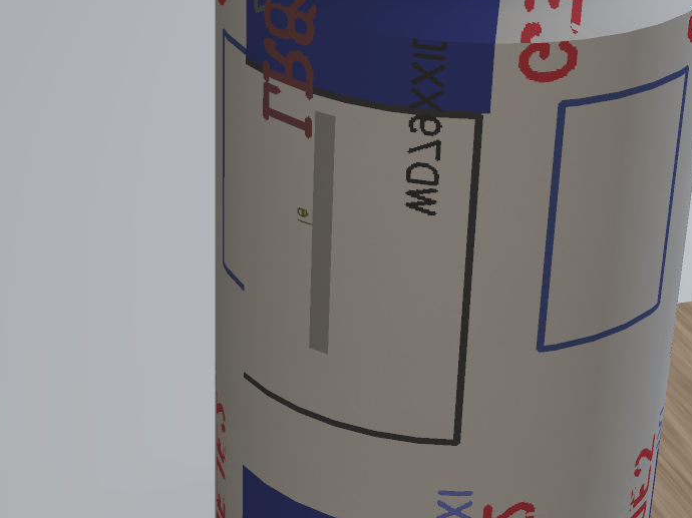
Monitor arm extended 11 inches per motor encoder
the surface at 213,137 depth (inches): 21.9
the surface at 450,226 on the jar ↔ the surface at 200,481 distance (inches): 5.5
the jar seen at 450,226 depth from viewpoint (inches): 10.8
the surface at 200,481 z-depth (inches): 15.6
